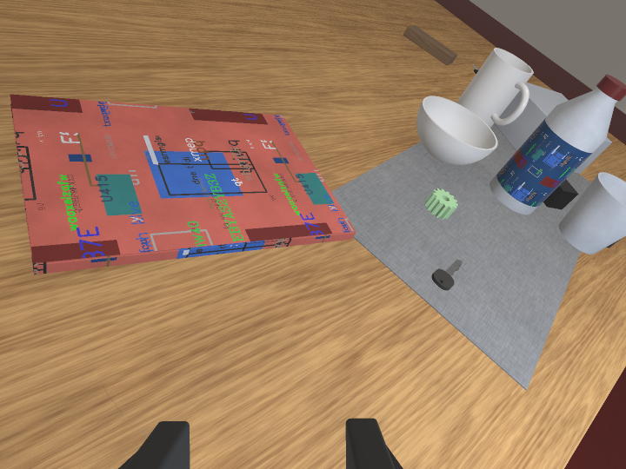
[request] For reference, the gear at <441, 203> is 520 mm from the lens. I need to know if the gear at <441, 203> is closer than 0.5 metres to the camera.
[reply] no
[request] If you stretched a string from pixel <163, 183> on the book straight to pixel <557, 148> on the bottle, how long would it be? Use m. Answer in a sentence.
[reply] I get 0.462 metres.
